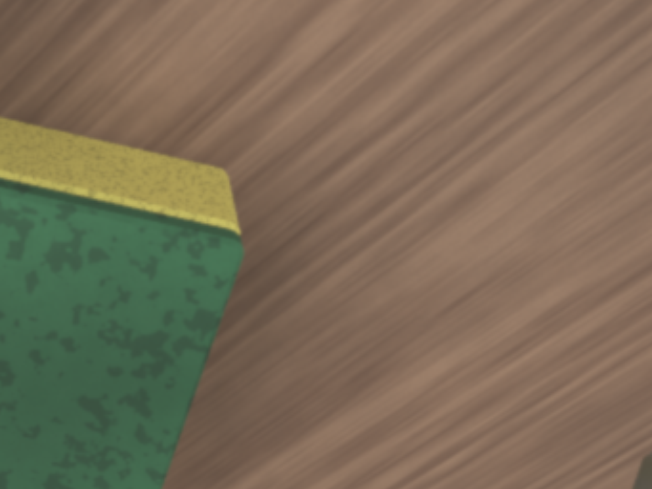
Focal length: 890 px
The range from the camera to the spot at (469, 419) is 0.239 m.
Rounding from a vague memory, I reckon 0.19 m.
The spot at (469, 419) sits 0.239 m from the camera.
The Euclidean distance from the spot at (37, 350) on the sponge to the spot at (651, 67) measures 0.137 m.
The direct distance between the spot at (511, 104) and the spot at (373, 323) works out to 0.059 m.
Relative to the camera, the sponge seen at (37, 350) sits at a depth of 0.166 m.
